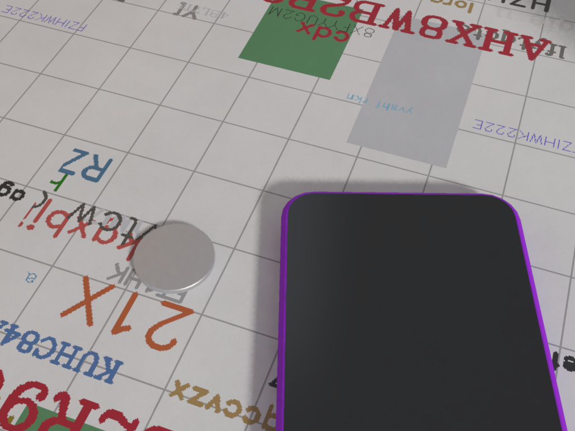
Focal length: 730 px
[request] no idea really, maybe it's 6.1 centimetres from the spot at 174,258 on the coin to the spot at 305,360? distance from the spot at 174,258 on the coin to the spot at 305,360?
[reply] Approximately 5.3 centimetres.
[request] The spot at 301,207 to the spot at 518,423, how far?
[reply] ~8.7 centimetres
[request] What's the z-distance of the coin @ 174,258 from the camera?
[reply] 22 centimetres, roughly.
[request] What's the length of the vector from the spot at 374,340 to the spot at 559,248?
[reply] My estimate is 7 centimetres.
